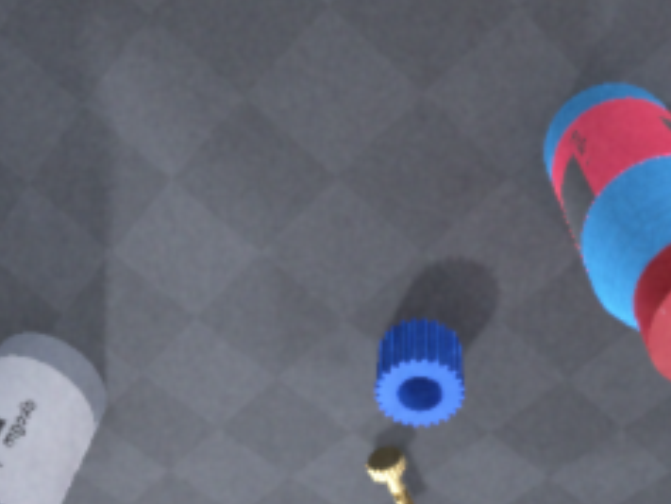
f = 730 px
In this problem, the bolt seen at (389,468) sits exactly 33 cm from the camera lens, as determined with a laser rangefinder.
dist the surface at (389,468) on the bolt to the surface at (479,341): 7.6 cm
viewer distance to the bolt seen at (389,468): 33 cm
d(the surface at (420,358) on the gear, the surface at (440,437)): 7.3 cm
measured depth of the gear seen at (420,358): 28.5 cm
